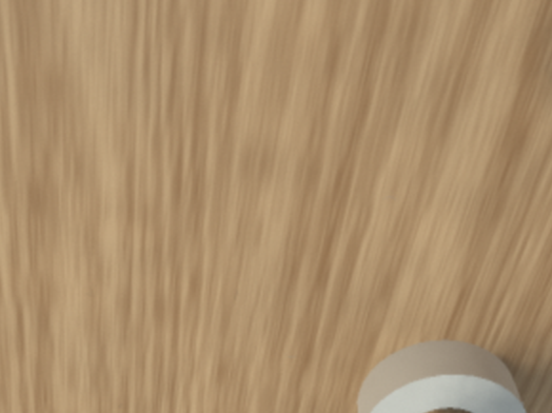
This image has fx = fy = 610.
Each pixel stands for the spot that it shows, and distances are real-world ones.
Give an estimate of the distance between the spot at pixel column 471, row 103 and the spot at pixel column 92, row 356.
about 161 millimetres
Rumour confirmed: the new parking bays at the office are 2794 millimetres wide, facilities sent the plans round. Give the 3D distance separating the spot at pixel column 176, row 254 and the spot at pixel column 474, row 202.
about 101 millimetres
